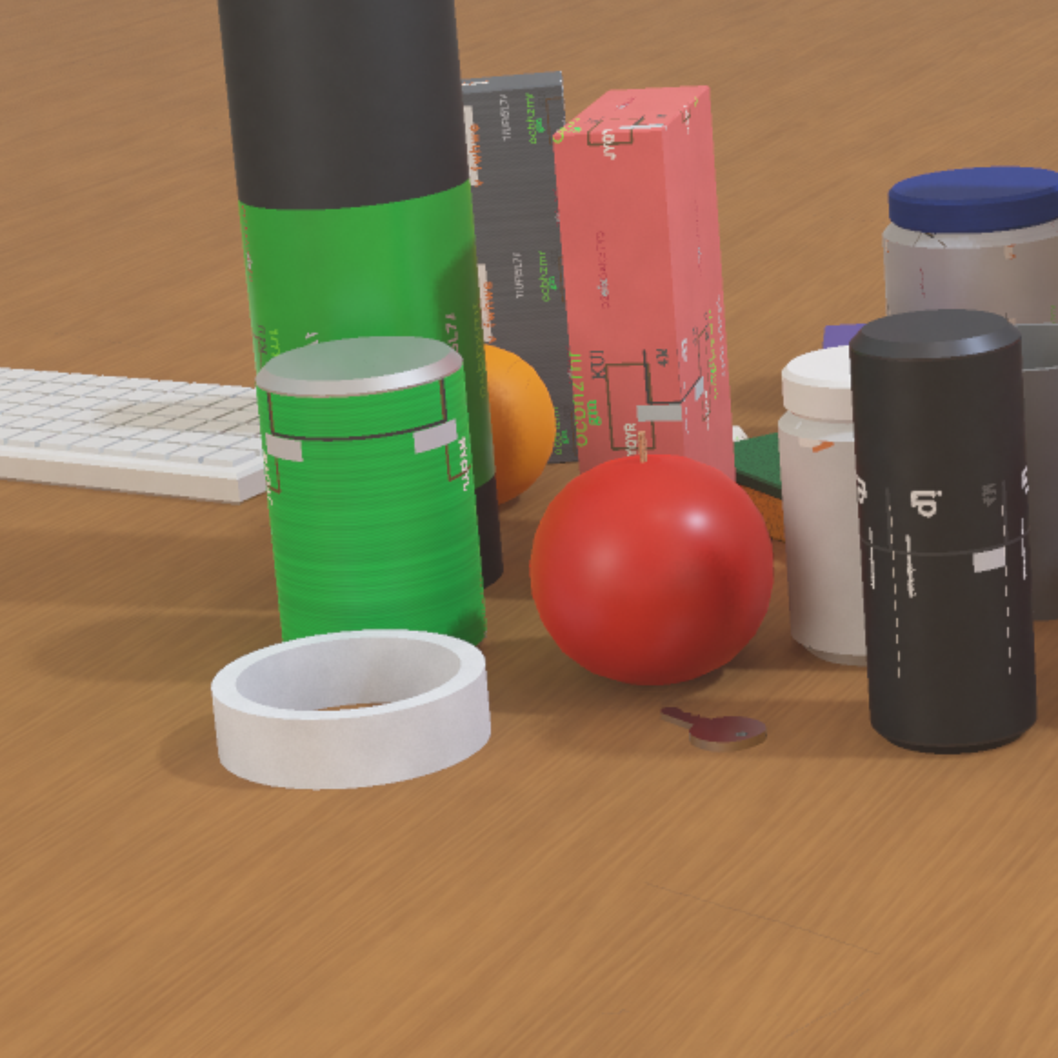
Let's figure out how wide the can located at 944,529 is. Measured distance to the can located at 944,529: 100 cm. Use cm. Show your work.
Distance = 100.0 cm (as stated)
Edges: (861, 536), (1028, 527)
Size in pixels = sqrt((1028 - 861)^2 + (536 - 527)^2) = 167 px
Focal length: about 3340 px
Actual size = distance * size in pixels / focal length = 100.0 * 167 / 3340 = 5.0 cm
